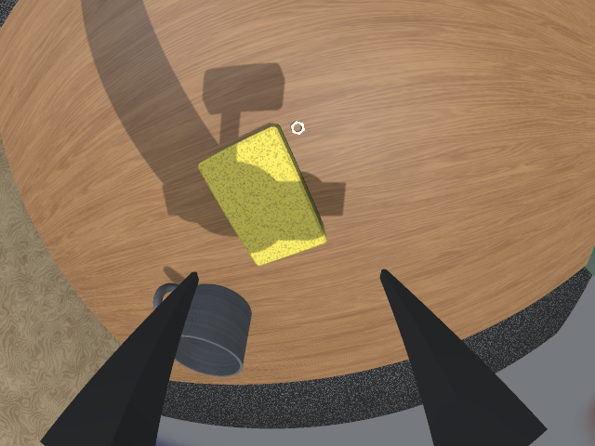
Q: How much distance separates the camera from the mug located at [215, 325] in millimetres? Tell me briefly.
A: About 211 millimeters from the camera.
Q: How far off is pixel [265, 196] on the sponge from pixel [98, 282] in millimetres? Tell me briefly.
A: roughly 319 millimeters
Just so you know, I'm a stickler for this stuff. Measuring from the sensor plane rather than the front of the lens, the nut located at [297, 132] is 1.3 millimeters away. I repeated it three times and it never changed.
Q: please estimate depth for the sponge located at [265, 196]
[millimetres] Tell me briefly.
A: The depth is 177 millimeters.
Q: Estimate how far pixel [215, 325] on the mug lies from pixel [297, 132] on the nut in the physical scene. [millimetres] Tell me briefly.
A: Somewhere around 194 millimeters.
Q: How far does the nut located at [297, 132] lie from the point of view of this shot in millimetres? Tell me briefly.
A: That 1.3 millimeters doesn't fit this picture. I'd estimate 177 millimeters.
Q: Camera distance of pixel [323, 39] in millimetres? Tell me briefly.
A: Depth: 145 millimeters.
